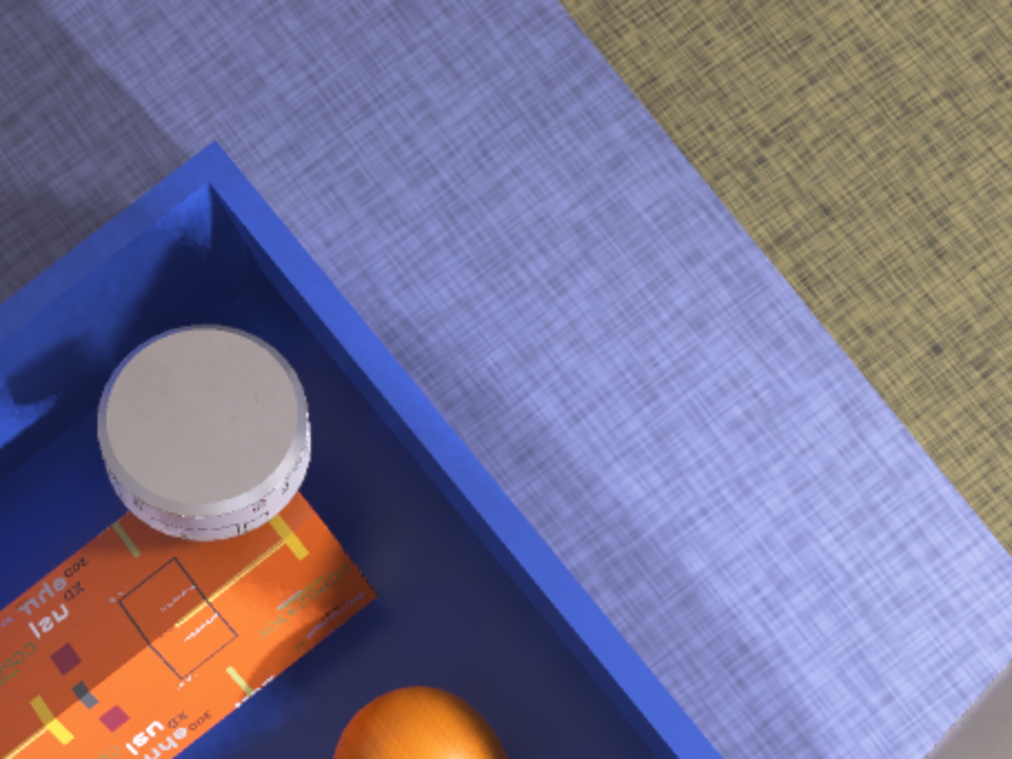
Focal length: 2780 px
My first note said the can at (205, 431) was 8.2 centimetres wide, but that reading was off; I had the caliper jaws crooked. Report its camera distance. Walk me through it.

Physical size ≈ 8.4 cm
Edges: (105, 457), (308, 407)
Size in pixels = √((308 - 105)² + (457 - 407)²) = 209 px
Depth = focal length · physical size / size in pixels = 2780 · 8.4 / 209 = 111.7 cm
